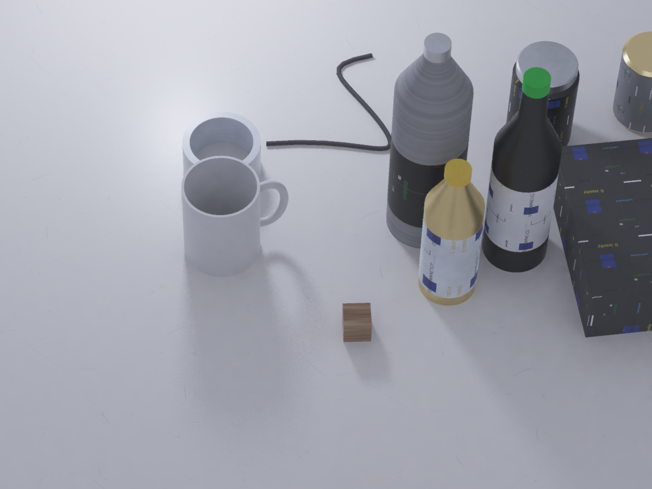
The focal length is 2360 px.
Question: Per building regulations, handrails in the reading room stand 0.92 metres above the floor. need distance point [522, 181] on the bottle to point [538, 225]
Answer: 0.09 metres

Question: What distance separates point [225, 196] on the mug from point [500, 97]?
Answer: 0.39 metres

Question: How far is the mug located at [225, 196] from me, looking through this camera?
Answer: 2.76 metres

